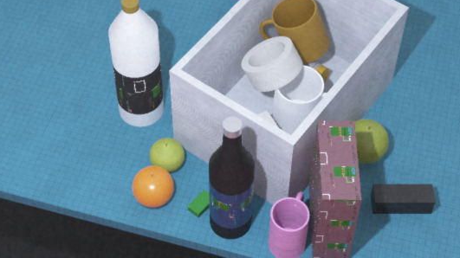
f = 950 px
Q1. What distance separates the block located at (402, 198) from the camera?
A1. 1.7 m.

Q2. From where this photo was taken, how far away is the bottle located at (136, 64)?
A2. 1.69 m.

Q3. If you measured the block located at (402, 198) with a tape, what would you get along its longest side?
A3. 0.11 m.

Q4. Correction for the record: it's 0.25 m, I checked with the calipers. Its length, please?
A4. 0.25 m.

